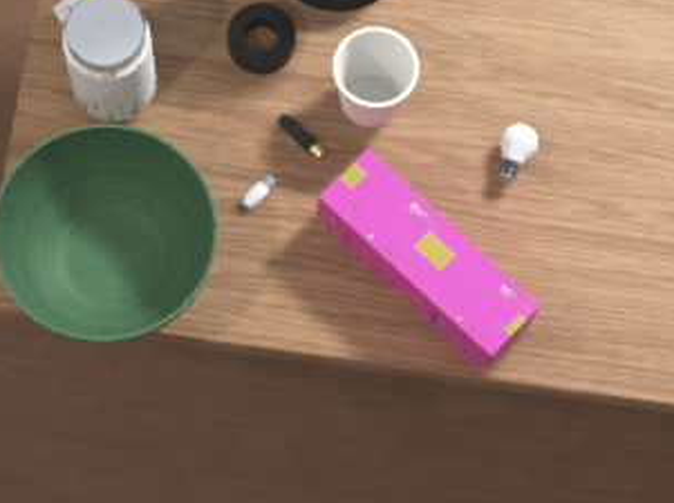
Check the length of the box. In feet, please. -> about 0.7 feet
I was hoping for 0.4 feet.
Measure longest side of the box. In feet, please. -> about 0.7 feet
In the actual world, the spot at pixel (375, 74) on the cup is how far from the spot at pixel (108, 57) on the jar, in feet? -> about 0.9 feet
